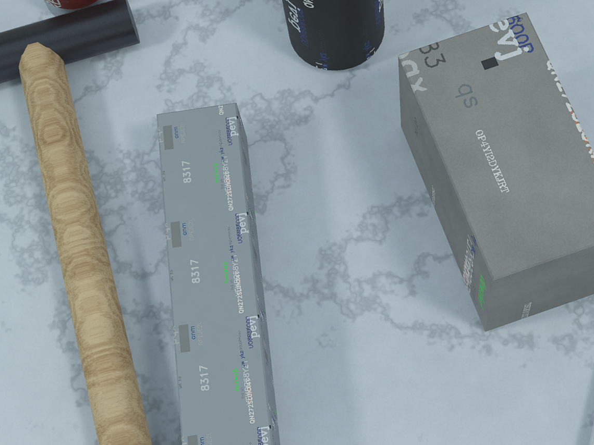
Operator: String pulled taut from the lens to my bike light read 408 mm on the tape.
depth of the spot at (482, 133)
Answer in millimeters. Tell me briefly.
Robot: I'd estimate 564 mm.
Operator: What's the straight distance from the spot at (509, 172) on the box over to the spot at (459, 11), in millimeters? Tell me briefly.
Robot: That's roughly 156 mm.
